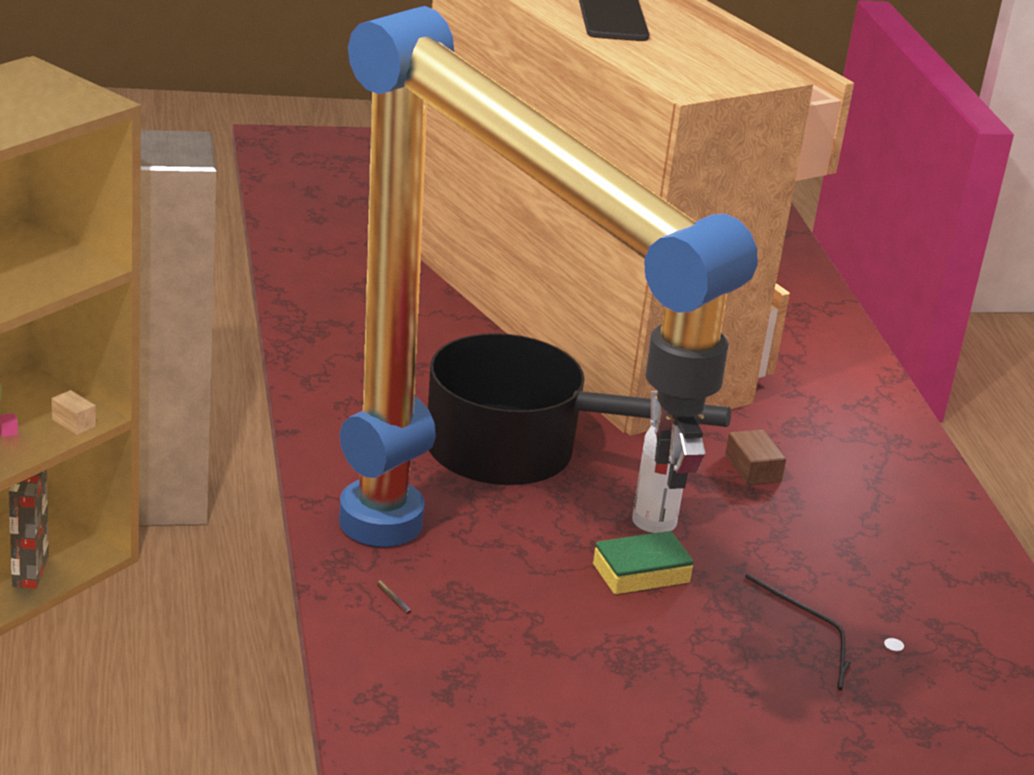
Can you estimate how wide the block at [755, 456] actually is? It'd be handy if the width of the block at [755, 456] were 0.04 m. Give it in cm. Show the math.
Depth ≈ 220.6 cm
Opposite edges: (728, 459), (782, 454)
Size in pixels = √((782 − 728)² + (459 − 454)²) = 54 px
Focal length ≈ 1980 px
Physical size = depth × size in pixels ÷ focal length = 220.6 × 54 ÷ 1980 = 6.0 cm
